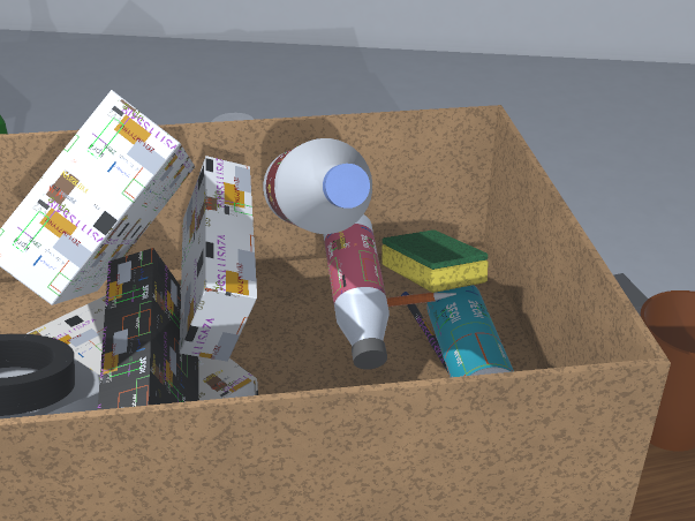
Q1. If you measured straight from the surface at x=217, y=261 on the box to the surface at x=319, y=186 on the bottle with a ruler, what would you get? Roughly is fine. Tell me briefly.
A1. It comes to 13 cm.

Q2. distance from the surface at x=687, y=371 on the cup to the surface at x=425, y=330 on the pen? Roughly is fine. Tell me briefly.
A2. It's about 26 cm.

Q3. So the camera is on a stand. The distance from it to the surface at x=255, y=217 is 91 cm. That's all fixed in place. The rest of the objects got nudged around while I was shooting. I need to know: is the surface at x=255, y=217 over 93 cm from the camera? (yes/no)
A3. No

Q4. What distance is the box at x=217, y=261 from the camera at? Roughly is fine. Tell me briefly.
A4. Depth: 70 cm.

